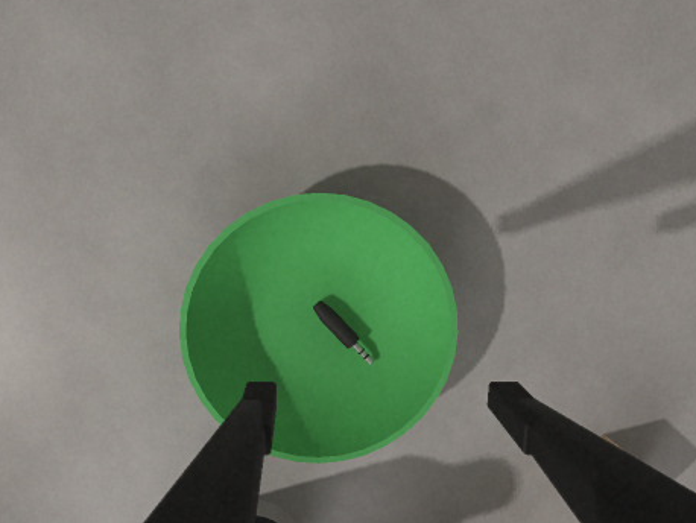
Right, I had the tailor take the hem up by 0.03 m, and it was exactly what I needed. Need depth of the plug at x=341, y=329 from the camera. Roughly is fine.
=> About 0.26 m
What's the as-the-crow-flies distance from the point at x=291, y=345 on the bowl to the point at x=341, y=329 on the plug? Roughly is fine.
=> About 0.03 m
